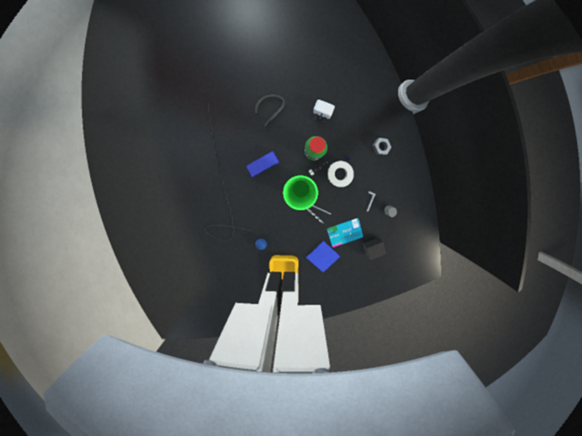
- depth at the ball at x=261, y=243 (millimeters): 527
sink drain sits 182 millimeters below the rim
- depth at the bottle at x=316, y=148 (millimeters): 379
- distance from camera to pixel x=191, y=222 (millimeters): 555
